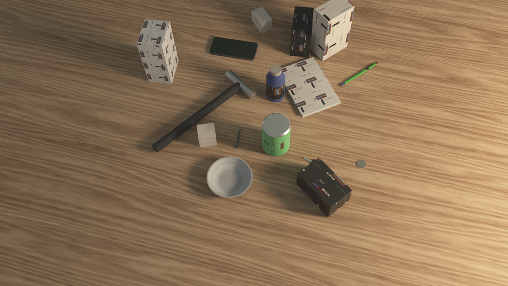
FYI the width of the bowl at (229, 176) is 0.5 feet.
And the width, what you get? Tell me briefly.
0.5 feet, going by the figure you gave.
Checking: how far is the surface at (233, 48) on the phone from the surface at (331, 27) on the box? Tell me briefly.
1.3 feet
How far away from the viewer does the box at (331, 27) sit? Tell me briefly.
6.2 feet.
